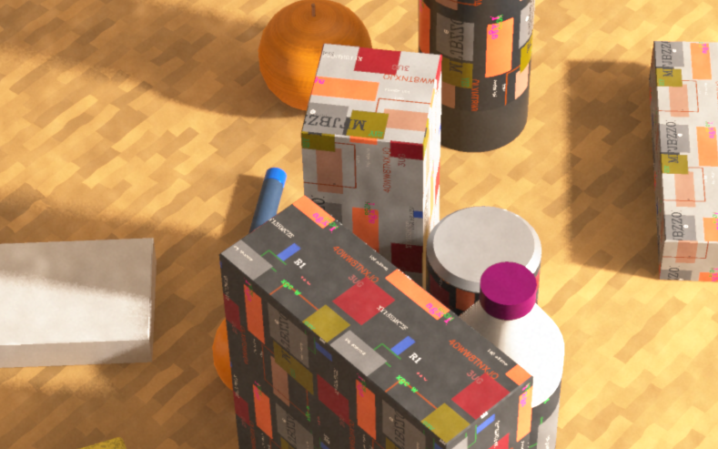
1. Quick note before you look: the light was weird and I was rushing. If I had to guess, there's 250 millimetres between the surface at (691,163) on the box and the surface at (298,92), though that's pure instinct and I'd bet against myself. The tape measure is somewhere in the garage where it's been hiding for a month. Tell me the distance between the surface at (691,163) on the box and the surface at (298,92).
Straight line: 265 millimetres.
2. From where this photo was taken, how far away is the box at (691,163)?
1324 millimetres.
